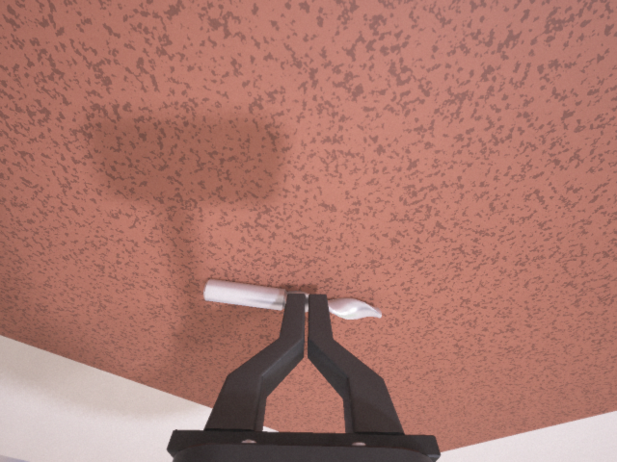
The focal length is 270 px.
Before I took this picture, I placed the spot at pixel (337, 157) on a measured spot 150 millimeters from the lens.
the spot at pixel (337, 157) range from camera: 150 millimeters
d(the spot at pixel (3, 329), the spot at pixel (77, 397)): 168 millimeters
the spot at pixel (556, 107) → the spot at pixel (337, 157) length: 109 millimeters
